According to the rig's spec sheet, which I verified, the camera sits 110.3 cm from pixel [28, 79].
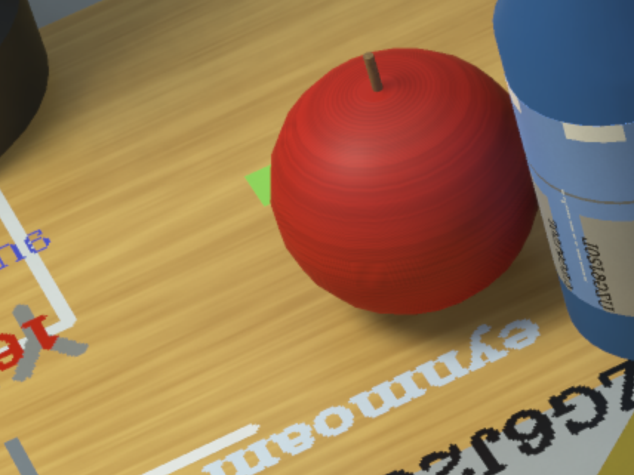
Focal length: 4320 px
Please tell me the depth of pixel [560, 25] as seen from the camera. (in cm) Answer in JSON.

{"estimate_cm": 93.8}

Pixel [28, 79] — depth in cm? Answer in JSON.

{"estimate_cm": 110.3}

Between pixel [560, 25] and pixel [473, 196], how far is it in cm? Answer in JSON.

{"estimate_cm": 6.5}

